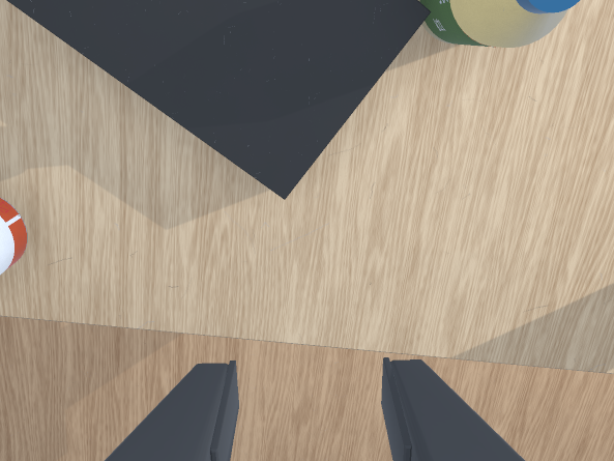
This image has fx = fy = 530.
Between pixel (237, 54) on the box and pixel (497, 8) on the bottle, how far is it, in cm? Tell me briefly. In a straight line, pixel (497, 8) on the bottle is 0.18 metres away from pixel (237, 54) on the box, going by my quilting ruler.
Going straight from pixel (497, 8) on the bottle to pixel (237, 54) on the box covers 18 centimeters.

